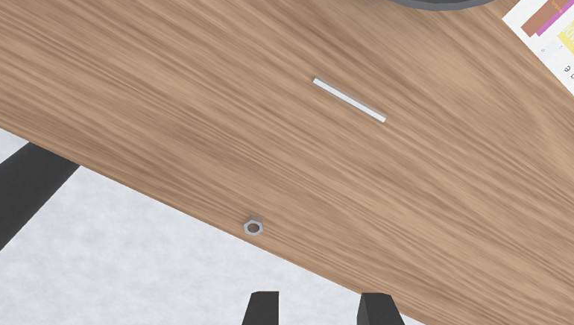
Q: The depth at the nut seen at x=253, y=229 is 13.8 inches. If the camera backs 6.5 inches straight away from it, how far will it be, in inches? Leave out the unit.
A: 20.3
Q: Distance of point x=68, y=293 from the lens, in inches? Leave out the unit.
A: 75
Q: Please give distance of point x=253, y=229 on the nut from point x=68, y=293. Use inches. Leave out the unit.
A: 79.3
